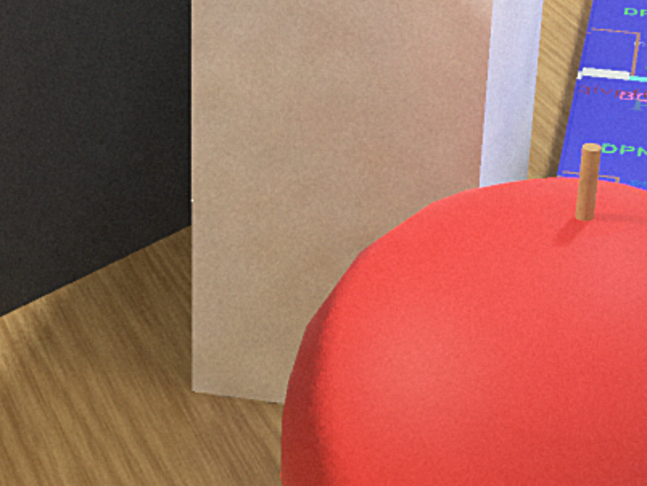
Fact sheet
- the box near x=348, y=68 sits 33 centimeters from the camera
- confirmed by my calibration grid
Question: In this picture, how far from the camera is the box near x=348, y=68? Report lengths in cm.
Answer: 33 cm

